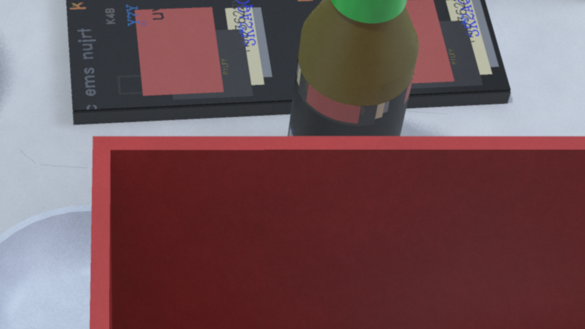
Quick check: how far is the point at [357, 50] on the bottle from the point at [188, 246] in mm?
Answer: 175
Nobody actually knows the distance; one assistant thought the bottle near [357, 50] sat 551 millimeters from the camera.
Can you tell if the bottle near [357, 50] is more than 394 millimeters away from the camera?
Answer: yes
